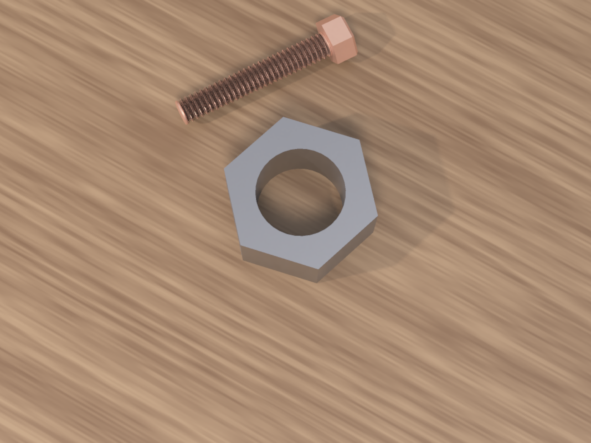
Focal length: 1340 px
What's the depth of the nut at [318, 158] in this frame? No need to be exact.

approx. 0.38 meters

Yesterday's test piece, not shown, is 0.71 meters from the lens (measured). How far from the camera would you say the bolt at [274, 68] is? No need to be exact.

approx. 0.39 meters

